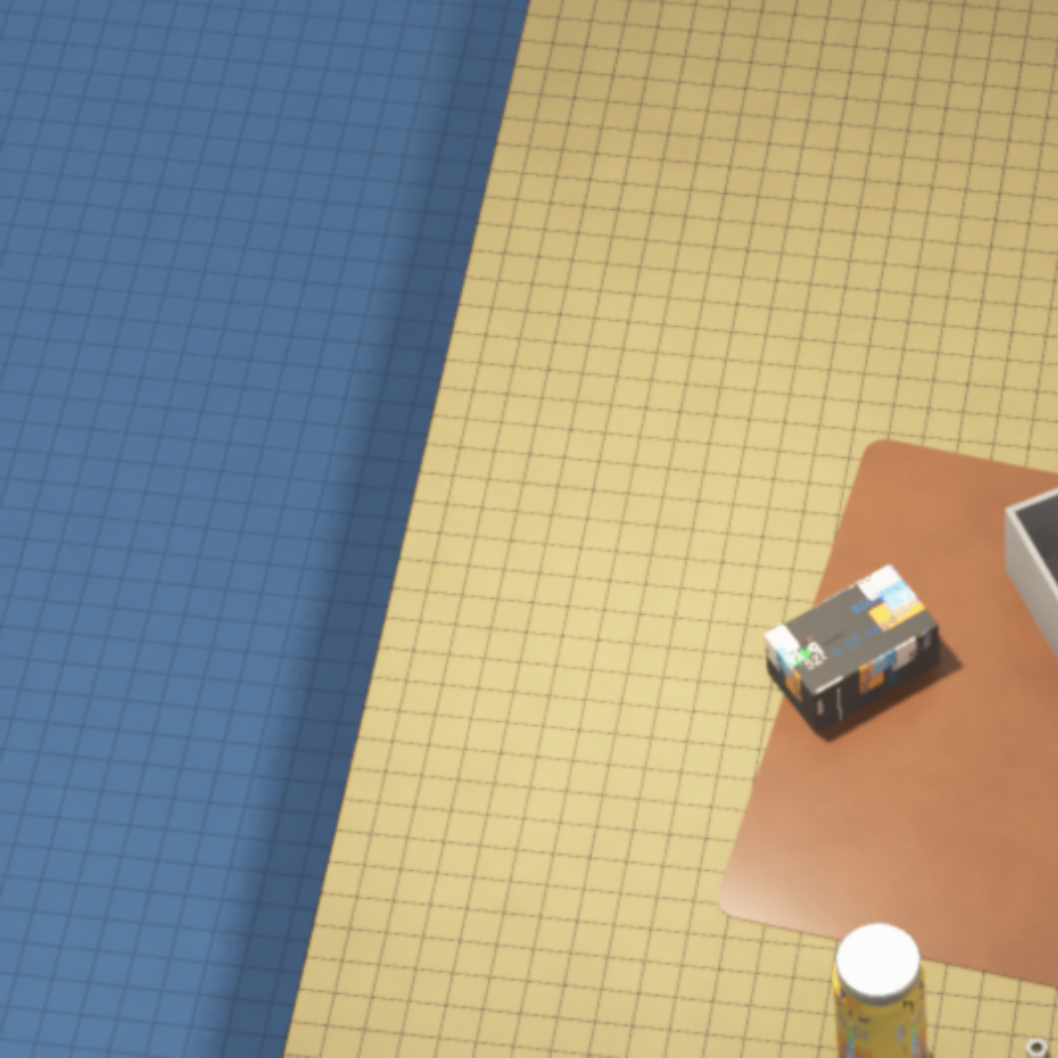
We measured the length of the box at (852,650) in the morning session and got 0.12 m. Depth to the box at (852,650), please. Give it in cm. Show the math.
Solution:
Real size = 12.0 cm (from the question)
Edges: (781, 689), (924, 607)
Size in the image = √((924 - 781)² + (689 - 607)²) = 165 px
Focal length ≈ 5910 px
Distance from the camera = focal length · real size / size in the image = 5910 · 12.0 / 165 = 429.8 cm
